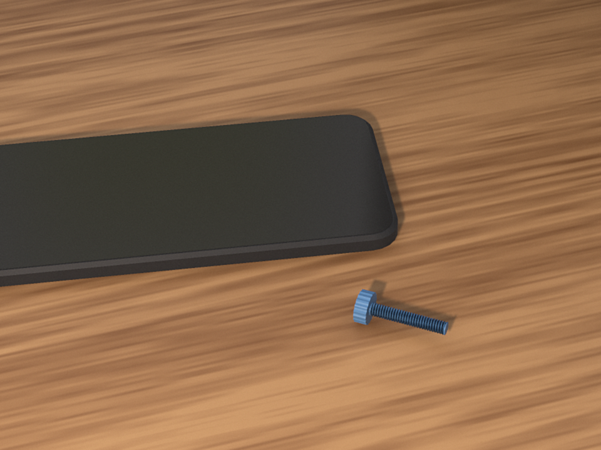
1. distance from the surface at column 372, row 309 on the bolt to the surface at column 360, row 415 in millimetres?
45
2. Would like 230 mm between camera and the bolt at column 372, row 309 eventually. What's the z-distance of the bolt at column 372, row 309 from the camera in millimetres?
553
